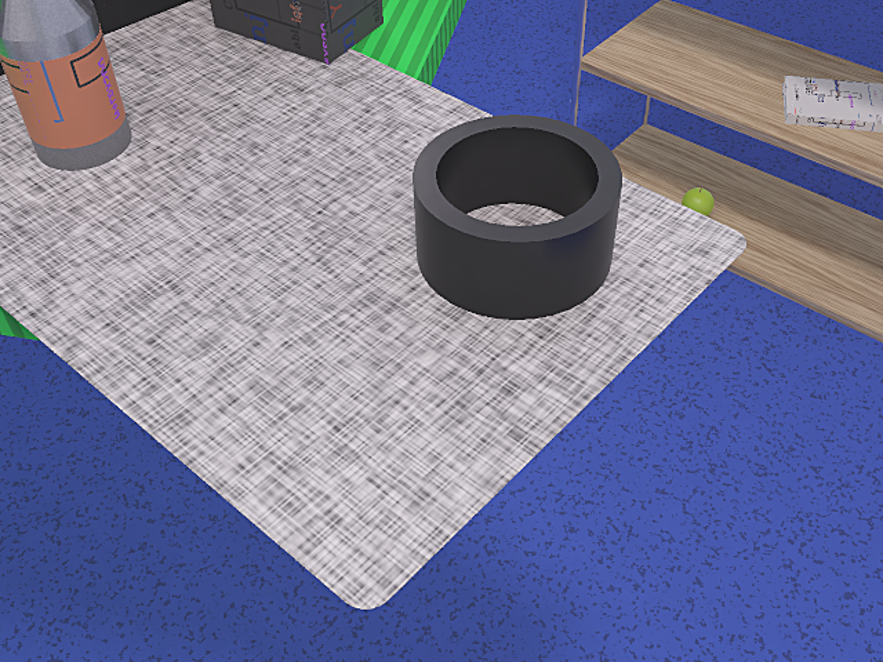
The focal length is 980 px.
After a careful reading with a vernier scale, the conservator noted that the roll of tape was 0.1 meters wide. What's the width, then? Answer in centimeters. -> 10 cm
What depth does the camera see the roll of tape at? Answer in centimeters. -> about 46.9 cm
